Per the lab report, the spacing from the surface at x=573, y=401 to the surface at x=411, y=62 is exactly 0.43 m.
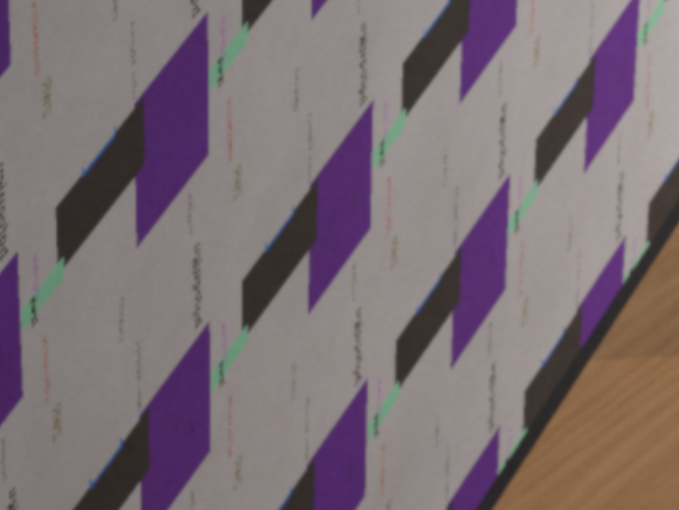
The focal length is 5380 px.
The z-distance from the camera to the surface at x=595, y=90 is 1.64 m.
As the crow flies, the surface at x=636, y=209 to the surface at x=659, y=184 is 0.02 m.
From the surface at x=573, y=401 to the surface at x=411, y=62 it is 0.43 m.
